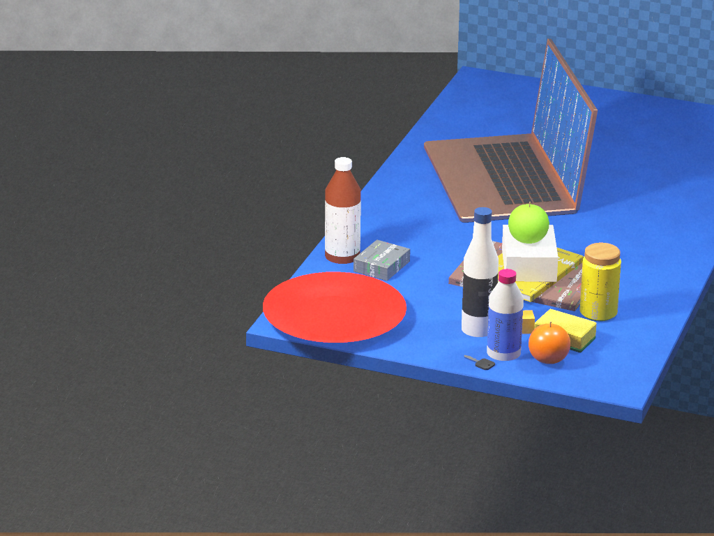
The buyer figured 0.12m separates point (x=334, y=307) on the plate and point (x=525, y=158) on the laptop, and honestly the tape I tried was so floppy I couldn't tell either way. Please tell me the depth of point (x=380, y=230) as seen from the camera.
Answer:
4.66m.
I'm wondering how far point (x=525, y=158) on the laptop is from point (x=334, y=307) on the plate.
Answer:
0.7m.
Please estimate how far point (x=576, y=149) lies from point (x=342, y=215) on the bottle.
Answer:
0.51m.
